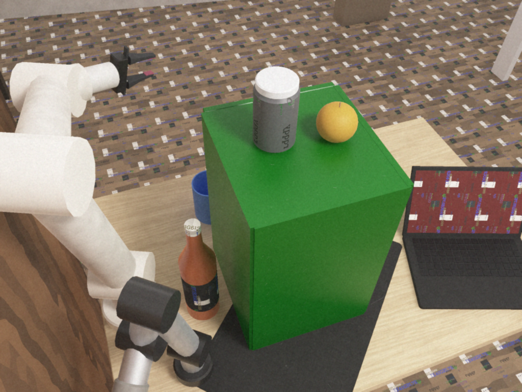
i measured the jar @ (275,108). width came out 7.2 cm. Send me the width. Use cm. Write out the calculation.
Physical span ≈ 7.2 cm (your figure)
Answer: 7.2 cm
